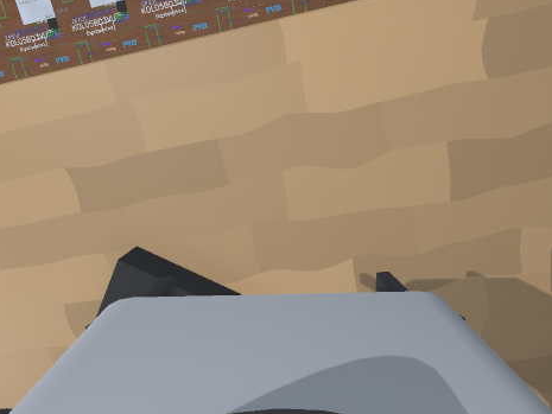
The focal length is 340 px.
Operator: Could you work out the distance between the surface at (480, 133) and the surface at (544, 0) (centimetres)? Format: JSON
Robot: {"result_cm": 11.6}
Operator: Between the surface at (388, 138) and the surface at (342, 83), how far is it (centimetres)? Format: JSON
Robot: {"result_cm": 6.6}
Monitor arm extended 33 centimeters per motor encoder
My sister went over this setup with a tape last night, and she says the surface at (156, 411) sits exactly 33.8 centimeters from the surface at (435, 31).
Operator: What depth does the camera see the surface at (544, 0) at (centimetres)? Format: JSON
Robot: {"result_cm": 28}
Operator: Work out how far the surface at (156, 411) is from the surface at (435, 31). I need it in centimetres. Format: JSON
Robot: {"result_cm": 33.8}
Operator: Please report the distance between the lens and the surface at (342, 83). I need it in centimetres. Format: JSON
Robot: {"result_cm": 30.7}
